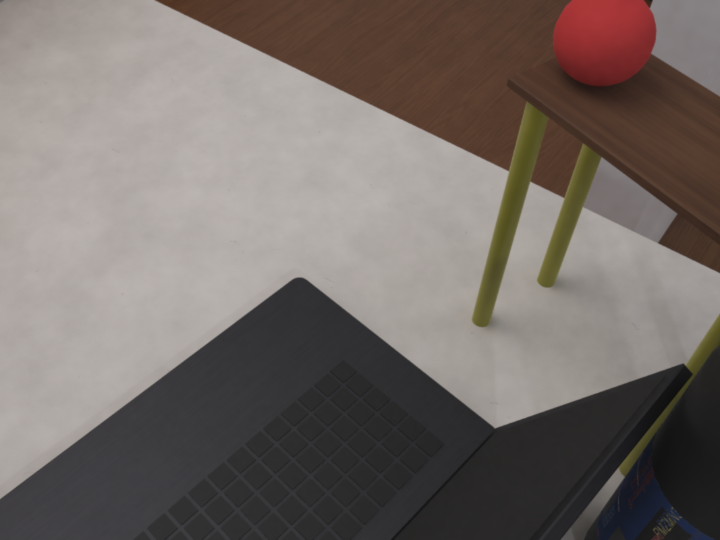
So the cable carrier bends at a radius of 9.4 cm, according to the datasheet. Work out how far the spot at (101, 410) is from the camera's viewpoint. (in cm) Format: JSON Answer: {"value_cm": 62.9}
